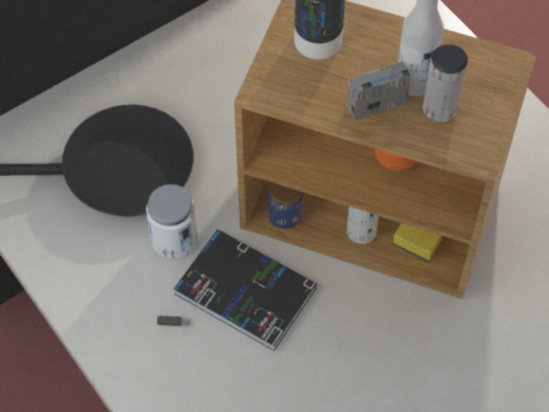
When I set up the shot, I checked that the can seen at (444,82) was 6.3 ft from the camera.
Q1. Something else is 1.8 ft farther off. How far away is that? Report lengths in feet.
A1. 8.1 ft

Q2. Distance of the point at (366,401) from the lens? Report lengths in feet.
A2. 7.2 ft

